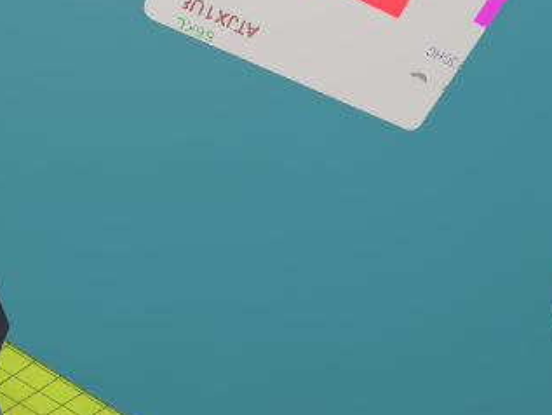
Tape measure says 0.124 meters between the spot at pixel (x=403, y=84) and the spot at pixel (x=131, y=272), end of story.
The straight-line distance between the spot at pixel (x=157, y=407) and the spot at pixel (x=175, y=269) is 0.085 meters.
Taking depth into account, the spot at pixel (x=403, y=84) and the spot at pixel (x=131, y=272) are 0.124 meters apart.
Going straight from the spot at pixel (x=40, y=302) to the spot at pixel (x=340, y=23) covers 0.16 meters.
